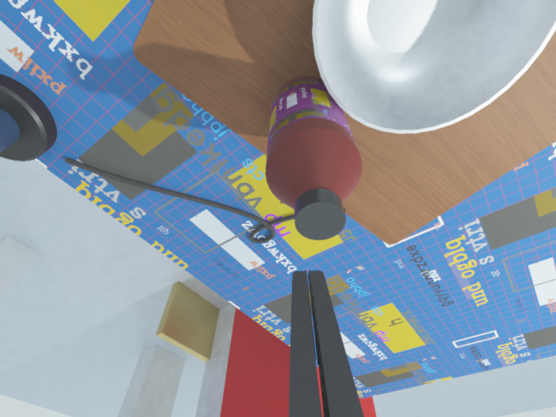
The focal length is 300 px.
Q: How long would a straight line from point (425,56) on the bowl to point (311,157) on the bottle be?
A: ~17.4 cm
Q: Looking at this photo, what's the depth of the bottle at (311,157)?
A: ~18.9 cm
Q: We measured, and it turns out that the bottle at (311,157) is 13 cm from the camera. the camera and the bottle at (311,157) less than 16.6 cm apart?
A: Yep
